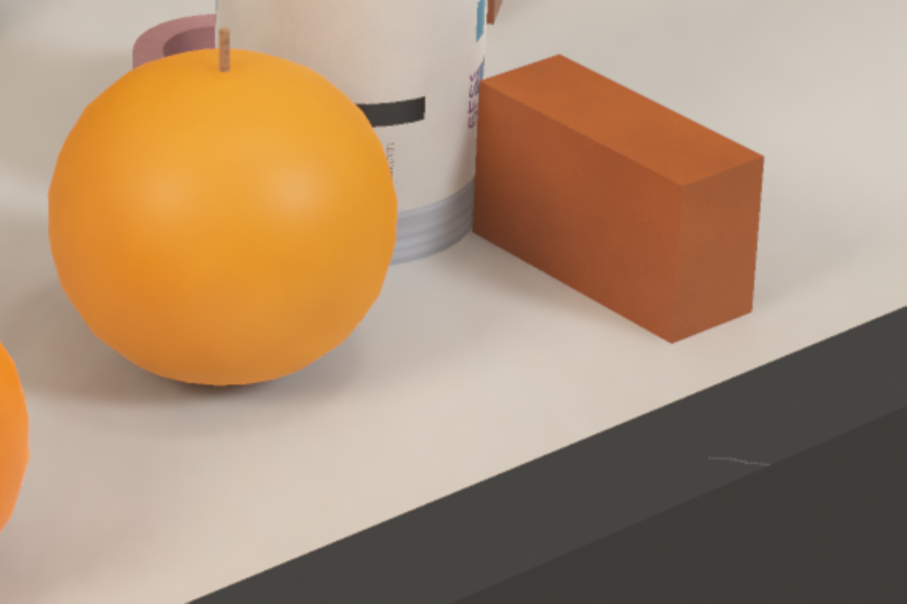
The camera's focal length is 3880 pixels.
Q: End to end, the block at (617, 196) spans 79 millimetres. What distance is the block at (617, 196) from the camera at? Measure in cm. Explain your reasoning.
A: Physical size = 7.9 cm, as given
Endpoints: (477, 130), (755, 268)
Apparent size = sqrt((755 - 477)^2 + (268 - 130)^2) = 310 px
Distance = focal length * physical size / apparent size = 3880 * 7.9 / 310 = 98.9 cm
